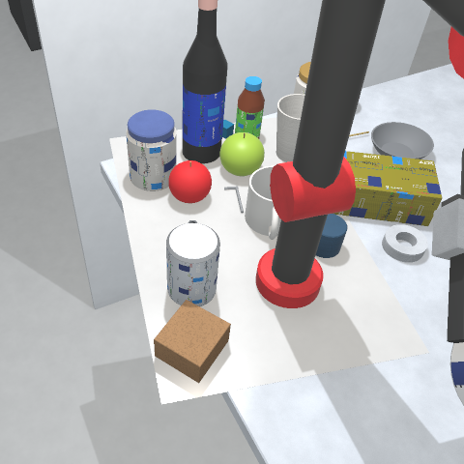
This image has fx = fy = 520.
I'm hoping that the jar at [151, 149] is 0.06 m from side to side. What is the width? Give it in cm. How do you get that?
Distance from the camera: about 89.1 cm
Endpoints: (128, 150), (176, 150)
Size in pixels = 176 - 128 = 48 px
Physical size = distance from the camera * size in pixels / focal length = 89.1 * 48 / 520 = 8.2 cm
